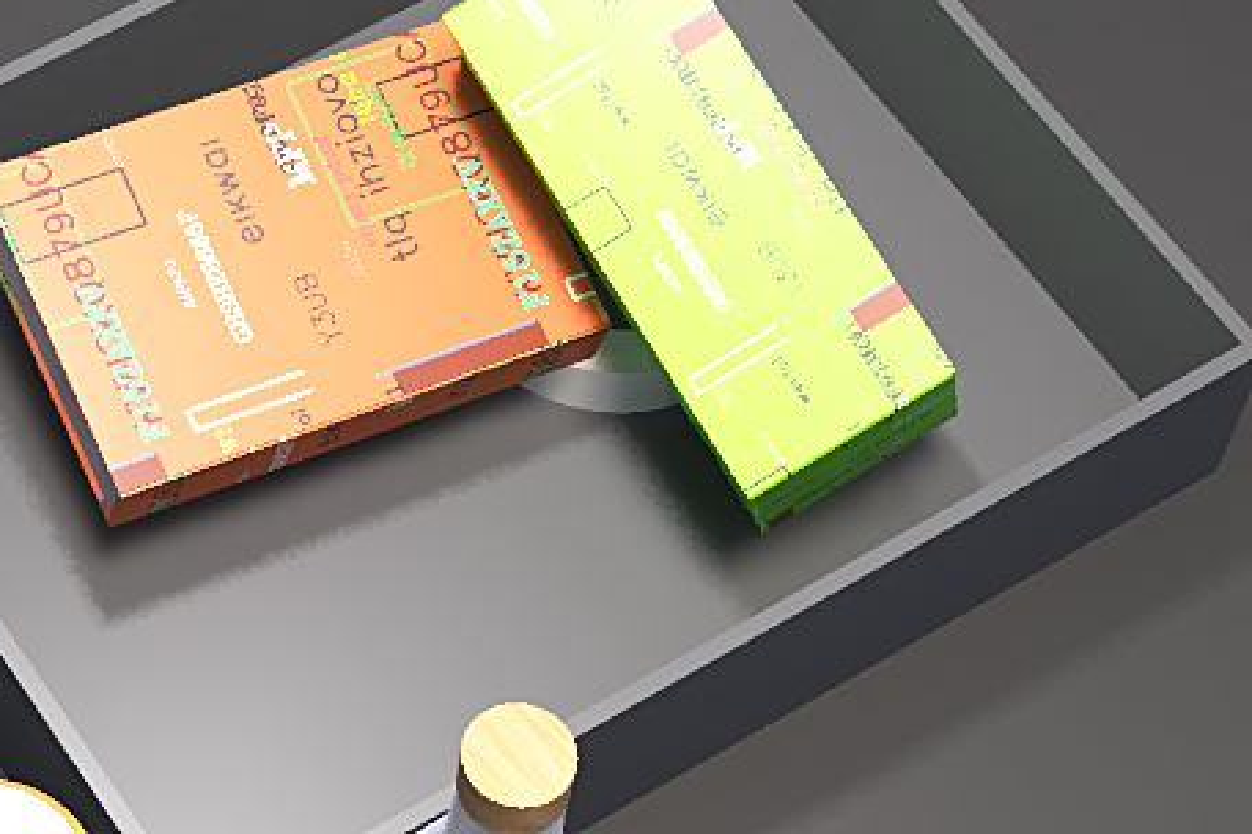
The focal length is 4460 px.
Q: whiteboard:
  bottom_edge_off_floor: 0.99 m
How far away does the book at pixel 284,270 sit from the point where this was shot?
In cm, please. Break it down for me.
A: Real span ≈ 12.2 cm
Opposite edges: (228, 92), (350, 439)
Apparent span = √((350 - 228)² + (439 - 92)²) = 368 px
Depth = focal length × real span / apparent span = 4460 × 12.2 / 368 = 147.9 cm
